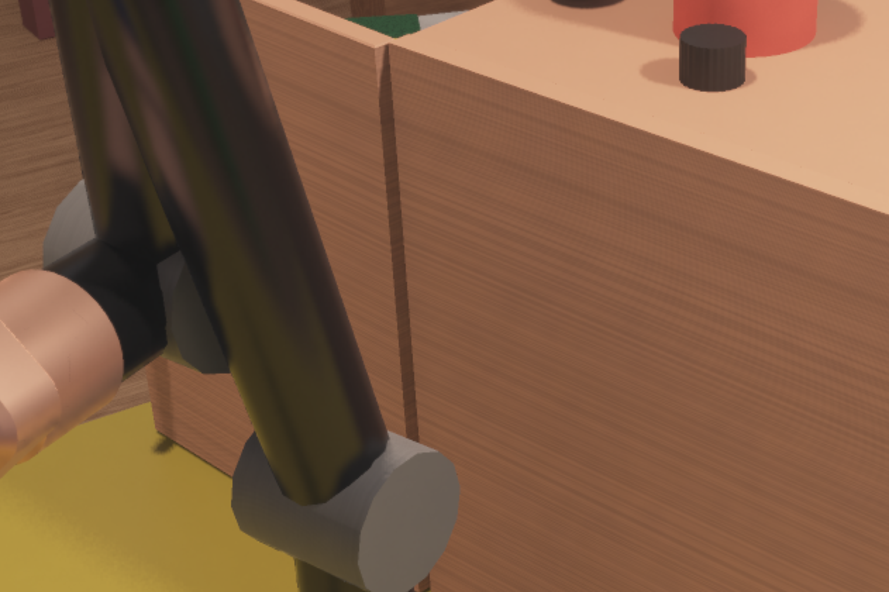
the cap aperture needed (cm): 3
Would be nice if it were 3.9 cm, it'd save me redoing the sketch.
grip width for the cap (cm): 3
